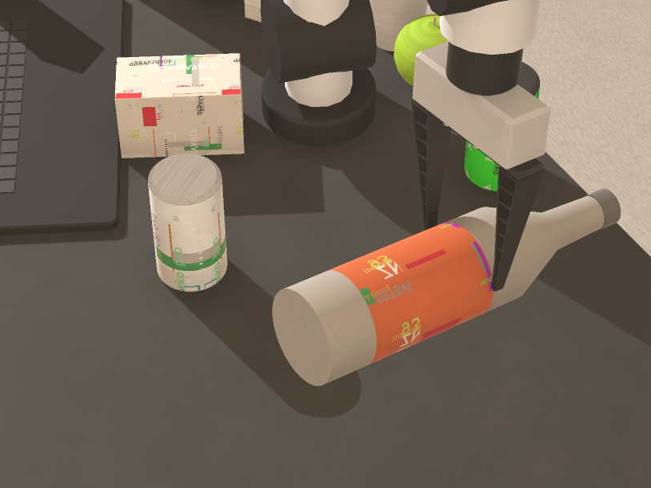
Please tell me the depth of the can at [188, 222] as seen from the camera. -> 169 centimeters
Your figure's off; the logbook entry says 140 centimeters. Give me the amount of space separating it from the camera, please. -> 140 centimeters
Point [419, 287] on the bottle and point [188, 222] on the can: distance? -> 30 centimeters
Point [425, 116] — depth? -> 118 centimeters
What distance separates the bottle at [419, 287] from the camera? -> 115 centimeters
